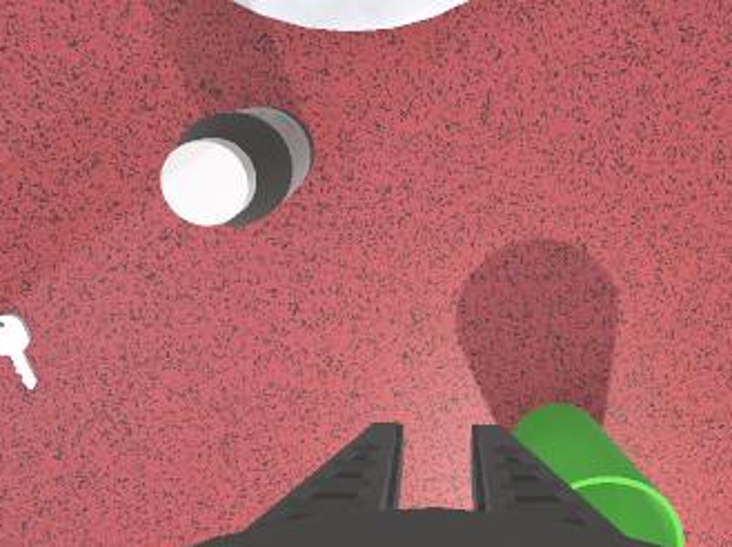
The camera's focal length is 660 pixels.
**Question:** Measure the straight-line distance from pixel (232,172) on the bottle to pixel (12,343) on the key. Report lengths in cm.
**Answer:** 21.7cm

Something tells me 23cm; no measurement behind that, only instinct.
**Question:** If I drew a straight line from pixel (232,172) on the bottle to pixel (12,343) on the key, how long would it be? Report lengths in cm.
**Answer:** 21.7cm

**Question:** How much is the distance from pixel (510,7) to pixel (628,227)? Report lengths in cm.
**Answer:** 13.4cm

